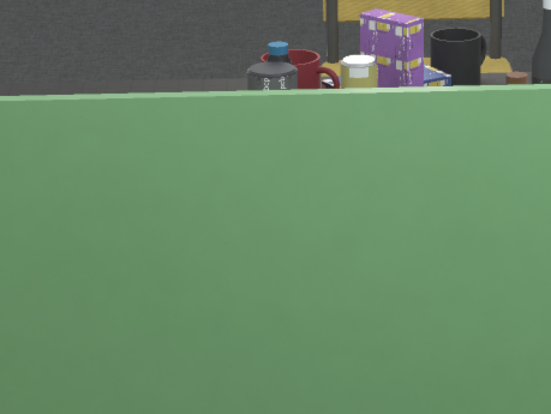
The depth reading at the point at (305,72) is 330 cm.
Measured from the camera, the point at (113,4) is 746 cm away.
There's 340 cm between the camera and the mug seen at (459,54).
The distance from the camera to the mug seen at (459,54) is 340 cm.
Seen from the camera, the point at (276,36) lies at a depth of 700 cm.
